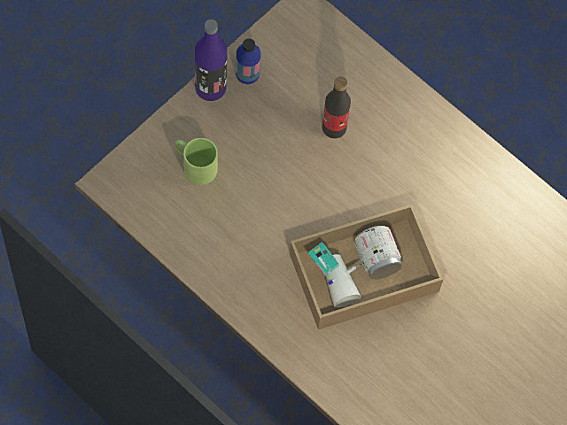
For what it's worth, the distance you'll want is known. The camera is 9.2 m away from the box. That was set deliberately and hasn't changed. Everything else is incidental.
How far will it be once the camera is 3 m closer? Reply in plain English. That would be 6.2 m.
